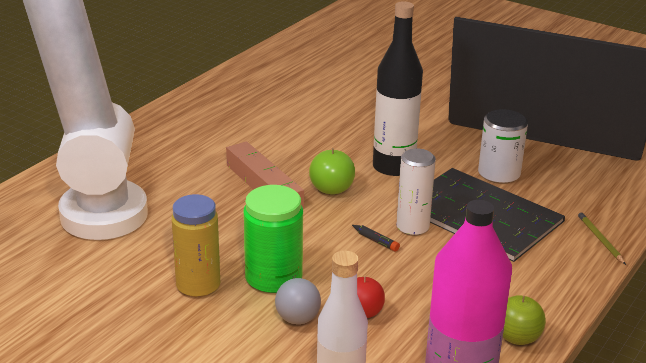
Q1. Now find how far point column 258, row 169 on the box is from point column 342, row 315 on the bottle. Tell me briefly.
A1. Looks like 0.567 meters.

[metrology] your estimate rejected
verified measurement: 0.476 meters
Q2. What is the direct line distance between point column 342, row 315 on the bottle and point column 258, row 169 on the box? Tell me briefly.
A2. 0.476 meters, going by the figure you gave.

